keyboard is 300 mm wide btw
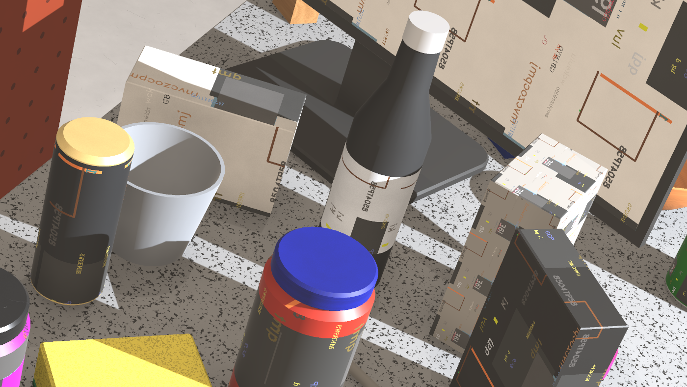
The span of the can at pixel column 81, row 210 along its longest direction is 139 mm.
